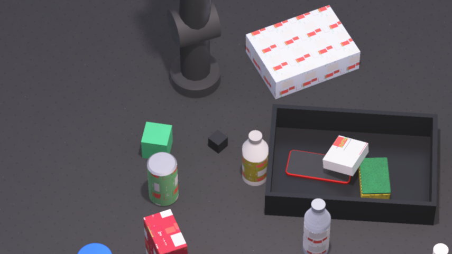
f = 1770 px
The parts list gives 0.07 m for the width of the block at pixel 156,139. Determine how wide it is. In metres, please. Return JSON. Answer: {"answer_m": 0.07}
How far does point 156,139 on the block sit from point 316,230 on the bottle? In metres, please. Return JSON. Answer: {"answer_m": 0.46}
